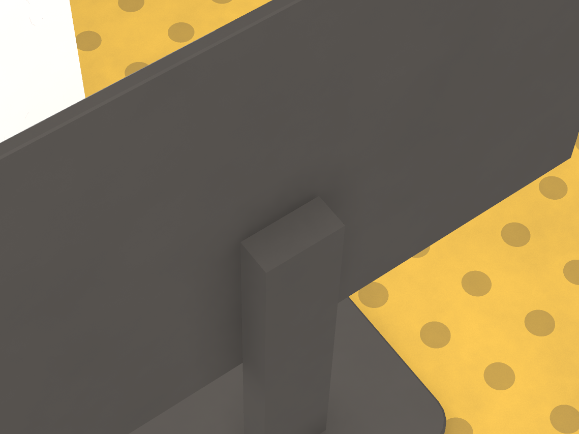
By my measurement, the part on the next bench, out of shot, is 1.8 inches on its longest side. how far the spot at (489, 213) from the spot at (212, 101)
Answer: Roughly 20.2 inches in a straight line.
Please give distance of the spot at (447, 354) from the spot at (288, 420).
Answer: It comes to 6.5 inches.
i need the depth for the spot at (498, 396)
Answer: I'd say 41.4 inches.
